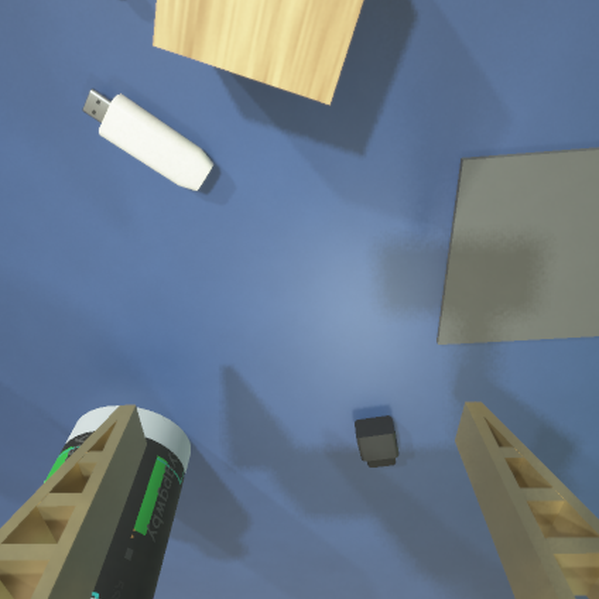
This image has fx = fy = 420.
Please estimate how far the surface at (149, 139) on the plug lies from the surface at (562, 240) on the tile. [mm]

150 millimetres.

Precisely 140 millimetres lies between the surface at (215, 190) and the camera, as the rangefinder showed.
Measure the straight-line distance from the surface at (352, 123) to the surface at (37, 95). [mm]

94 millimetres.

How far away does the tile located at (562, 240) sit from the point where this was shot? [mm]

146 millimetres.

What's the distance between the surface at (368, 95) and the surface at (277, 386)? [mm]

128 millimetres.

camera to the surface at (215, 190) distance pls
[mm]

140 millimetres.

